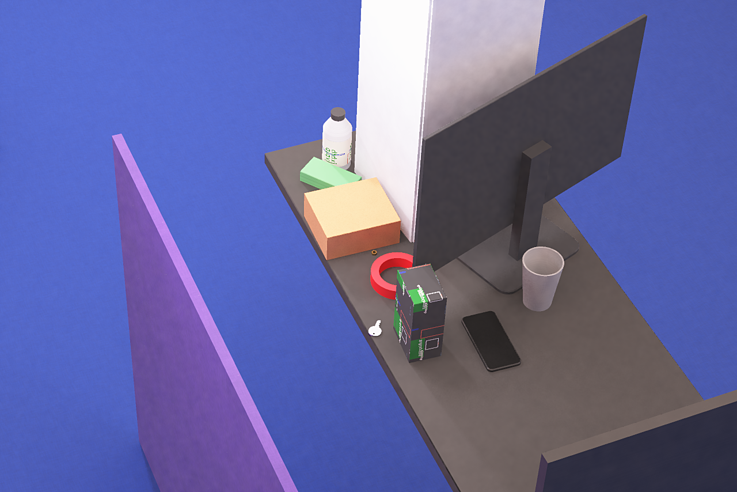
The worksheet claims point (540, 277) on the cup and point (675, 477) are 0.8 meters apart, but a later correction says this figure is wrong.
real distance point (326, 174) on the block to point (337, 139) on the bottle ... 0.08 meters
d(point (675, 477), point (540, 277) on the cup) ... 0.61 meters
